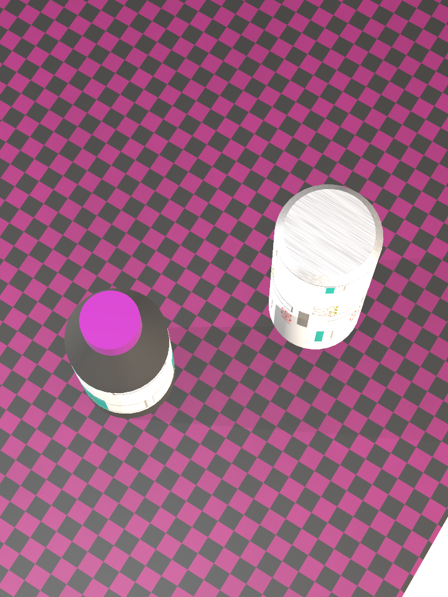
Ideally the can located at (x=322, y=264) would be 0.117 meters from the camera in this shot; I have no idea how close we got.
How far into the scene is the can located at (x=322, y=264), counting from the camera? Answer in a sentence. Relative to the camera, the can located at (x=322, y=264) sits at a depth of 0.625 meters.
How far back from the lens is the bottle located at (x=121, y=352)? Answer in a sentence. The depth at the bottle located at (x=121, y=352) is 0.642 meters.
